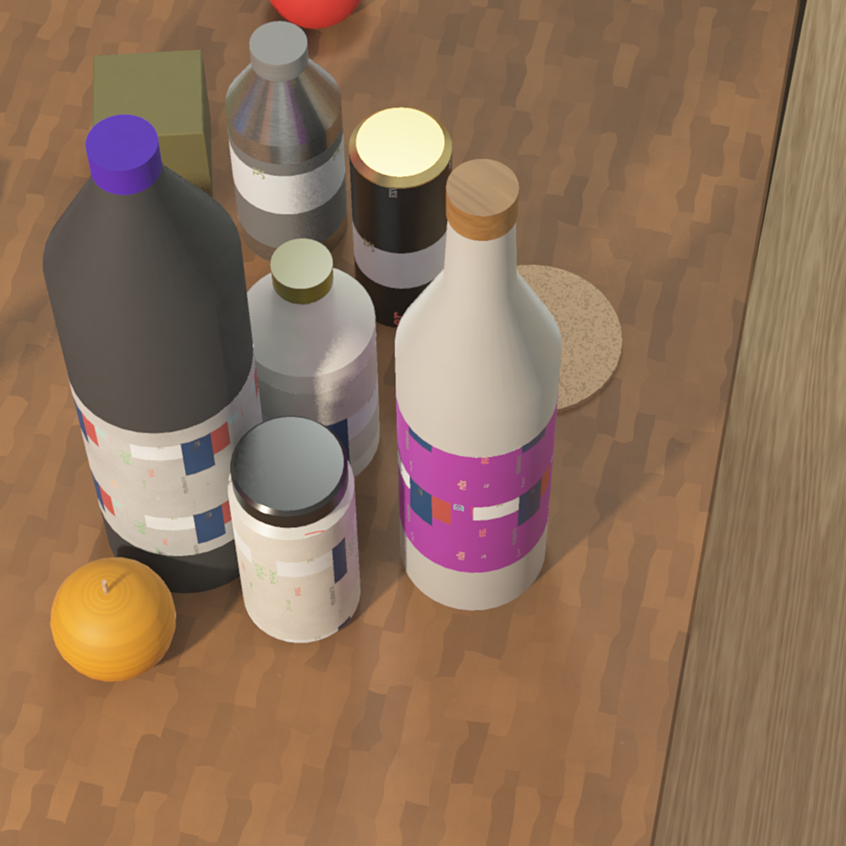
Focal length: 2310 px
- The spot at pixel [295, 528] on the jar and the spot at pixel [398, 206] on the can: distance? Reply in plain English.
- In the real scene, the spot at pixel [295, 528] on the jar and the spot at pixel [398, 206] on the can are separated by 19.6 cm, point to point.
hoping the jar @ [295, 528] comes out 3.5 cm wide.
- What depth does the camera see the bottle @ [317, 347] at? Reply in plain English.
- The bottle @ [317, 347] has a depth from the camera of 112.9 cm.
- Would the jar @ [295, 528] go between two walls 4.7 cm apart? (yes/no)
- No
